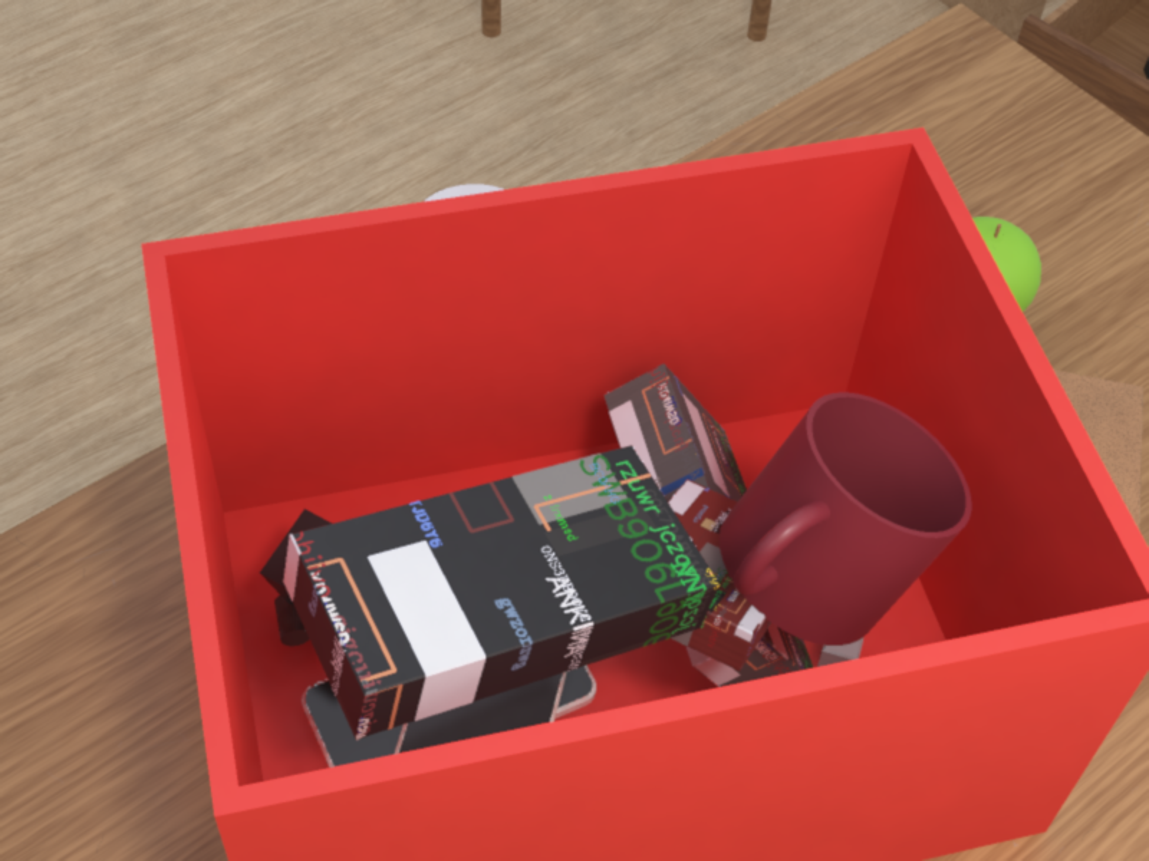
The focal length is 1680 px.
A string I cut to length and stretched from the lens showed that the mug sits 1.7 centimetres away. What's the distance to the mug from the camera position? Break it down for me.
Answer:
1.7 centimetres can't be right, so I'll go by the picture.
Real span ~ 11.9 cm
Endpoints: (764, 614), (920, 427)
Span in pixels = sqrt((920 - 764)**2 + (614 - 427)**2) = 244 px
Depth = focal length * real span / span in pixels = 1680 * 11.9 / 244 = 81.9 cm
